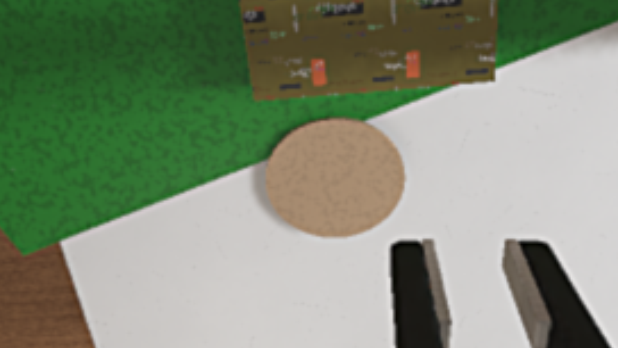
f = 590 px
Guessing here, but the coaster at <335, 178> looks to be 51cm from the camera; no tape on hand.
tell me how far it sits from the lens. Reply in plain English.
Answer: The coaster at <335, 178> sits 43.9cm from the camera.
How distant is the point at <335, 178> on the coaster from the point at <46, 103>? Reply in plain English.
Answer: The Euclidean distance from the point at <335, 178> on the coaster to the point at <46, 103> measures 20.9cm.
